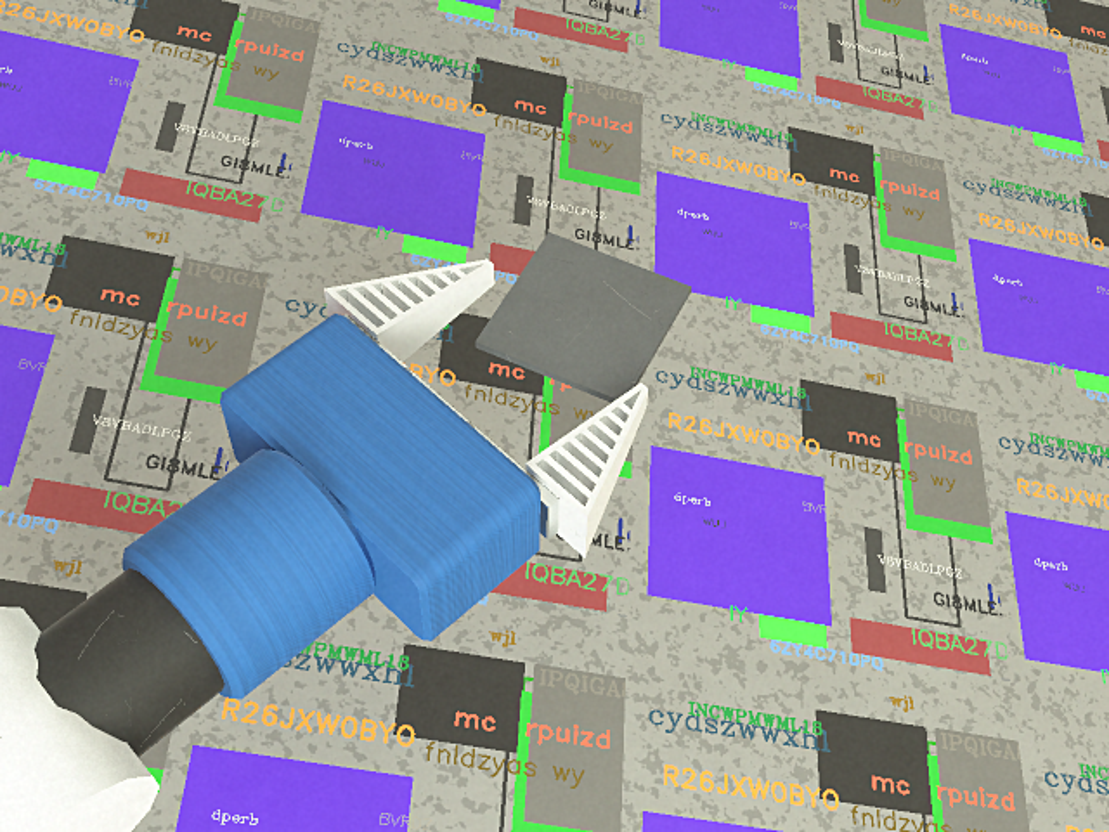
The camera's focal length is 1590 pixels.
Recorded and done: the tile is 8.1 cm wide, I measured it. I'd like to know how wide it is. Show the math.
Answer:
True size: about 8.1 cm (as stated)
Answer: 8.1 cm
